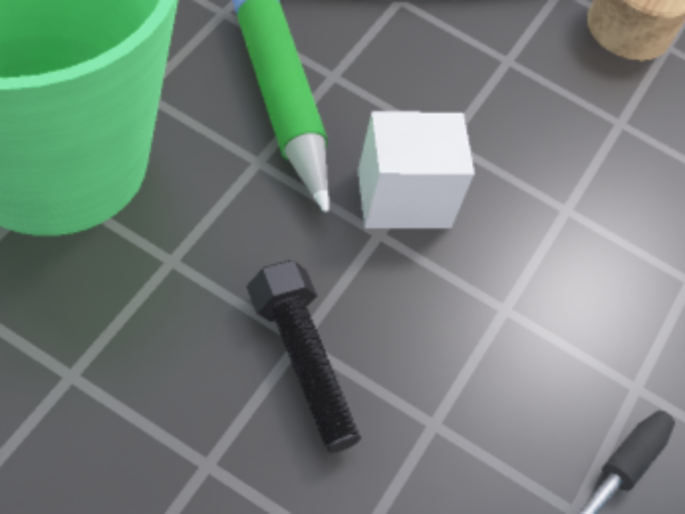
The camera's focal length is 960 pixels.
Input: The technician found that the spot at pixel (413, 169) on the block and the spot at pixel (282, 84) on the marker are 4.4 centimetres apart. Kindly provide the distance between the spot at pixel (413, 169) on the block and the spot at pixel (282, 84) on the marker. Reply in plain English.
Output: That's given as 4.4 centimetres.
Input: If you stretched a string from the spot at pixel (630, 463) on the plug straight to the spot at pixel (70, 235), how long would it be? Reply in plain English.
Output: It comes to 13.4 centimetres.
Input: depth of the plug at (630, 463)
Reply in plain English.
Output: Depth: 20 centimetres.
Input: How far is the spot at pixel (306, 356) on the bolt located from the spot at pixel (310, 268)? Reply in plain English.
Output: I get 2.8 centimetres.
